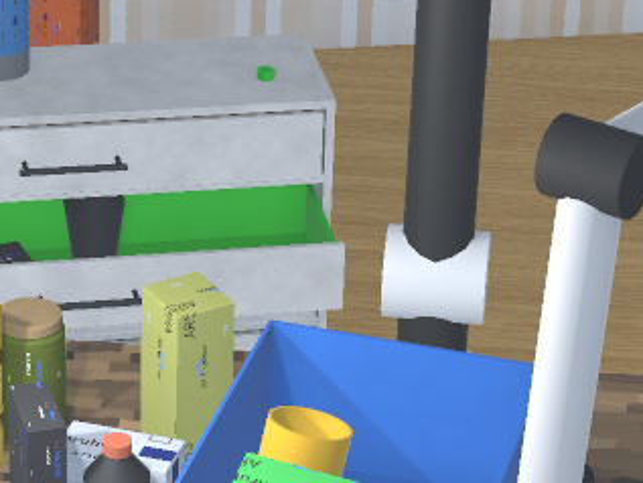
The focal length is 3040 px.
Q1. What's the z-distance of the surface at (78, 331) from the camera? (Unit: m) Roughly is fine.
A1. 4.6

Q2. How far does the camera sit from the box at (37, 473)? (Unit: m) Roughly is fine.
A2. 3

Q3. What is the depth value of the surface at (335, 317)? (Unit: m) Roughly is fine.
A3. 5.2

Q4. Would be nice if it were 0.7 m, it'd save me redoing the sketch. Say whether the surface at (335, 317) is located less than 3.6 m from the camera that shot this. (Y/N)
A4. N.

